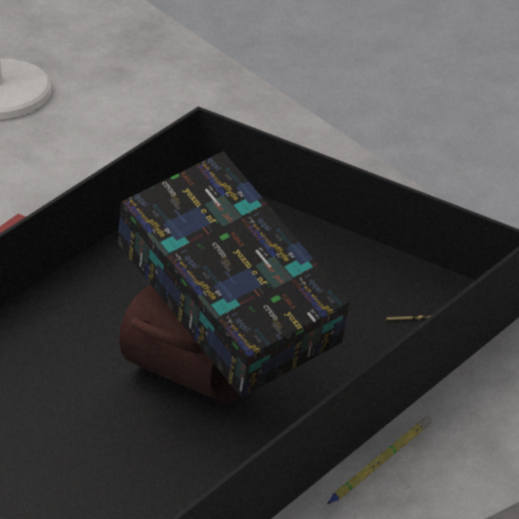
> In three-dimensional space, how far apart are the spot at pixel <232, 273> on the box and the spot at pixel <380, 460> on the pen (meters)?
approximately 0.2 m
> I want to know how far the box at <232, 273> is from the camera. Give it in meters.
approximately 2.53 m
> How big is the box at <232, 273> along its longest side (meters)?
approximately 0.2 m
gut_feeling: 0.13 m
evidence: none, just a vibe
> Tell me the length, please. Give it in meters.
approximately 0.2 m
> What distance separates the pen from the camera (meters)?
approximately 2.54 m
